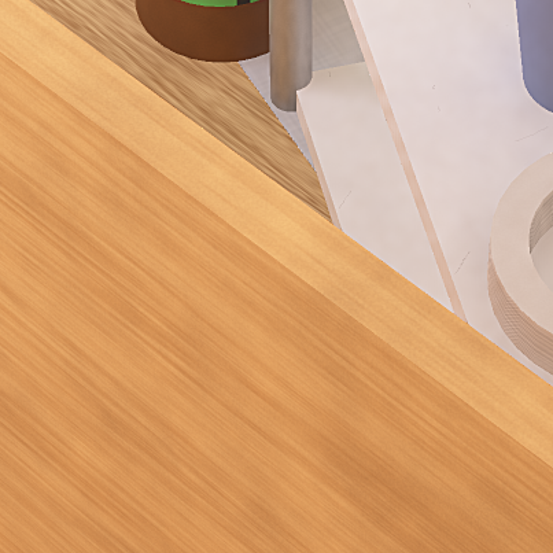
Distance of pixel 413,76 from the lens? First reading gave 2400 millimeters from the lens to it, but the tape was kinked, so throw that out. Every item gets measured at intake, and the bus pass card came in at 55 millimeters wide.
It's roughly 1152 millimeters from the lens.
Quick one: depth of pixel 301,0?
Somewhere near 1321 millimeters.
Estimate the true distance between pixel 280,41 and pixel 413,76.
Somewhere around 201 millimeters.
